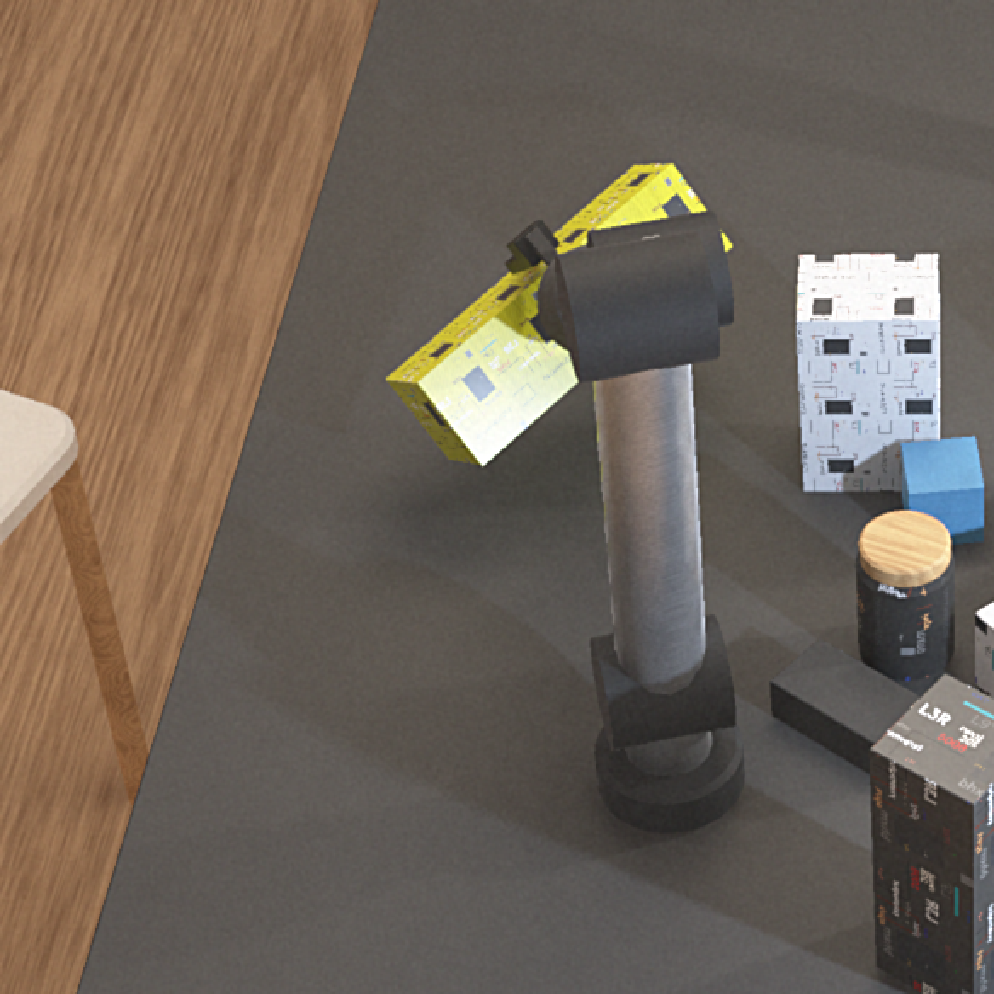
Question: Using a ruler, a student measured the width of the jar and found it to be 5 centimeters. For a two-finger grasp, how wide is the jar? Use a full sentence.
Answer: For the jar, the width is 5 centimeters.

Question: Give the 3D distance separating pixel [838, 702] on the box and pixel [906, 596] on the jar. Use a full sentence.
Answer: The distance from pixel [838, 702] on the box to pixel [906, 596] on the jar is 6 centimeters.

